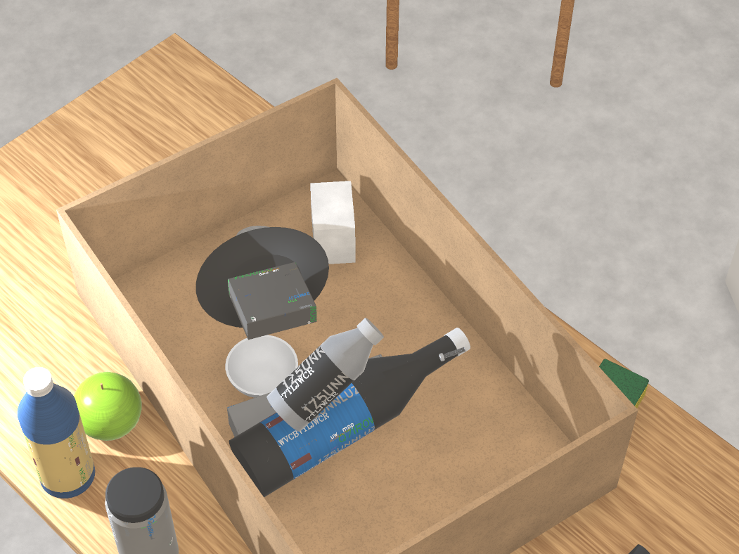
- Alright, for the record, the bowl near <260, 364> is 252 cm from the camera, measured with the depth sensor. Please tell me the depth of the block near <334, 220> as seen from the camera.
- 259 cm
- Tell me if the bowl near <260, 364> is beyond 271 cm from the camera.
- No
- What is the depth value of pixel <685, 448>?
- 244 cm
